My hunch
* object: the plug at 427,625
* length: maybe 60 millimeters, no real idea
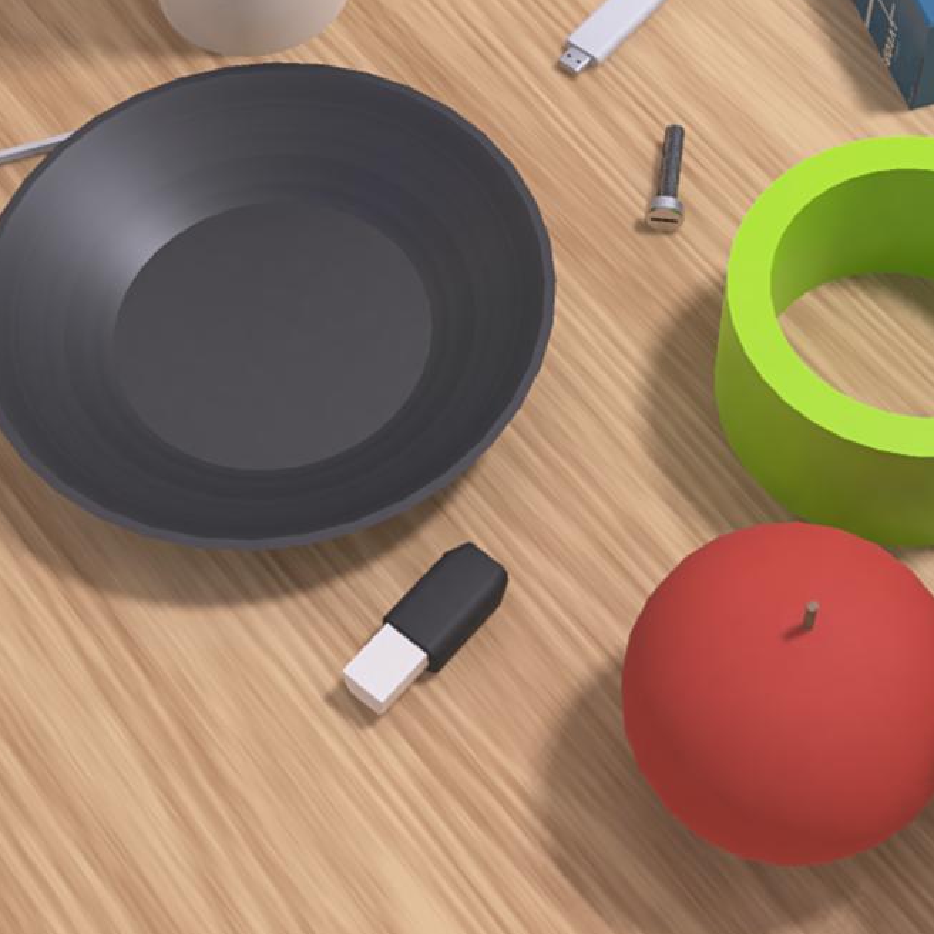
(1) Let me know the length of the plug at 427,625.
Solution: 49 millimeters.
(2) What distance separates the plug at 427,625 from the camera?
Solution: 521 millimeters.
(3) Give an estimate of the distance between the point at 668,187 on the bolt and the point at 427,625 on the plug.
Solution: 154 millimeters.
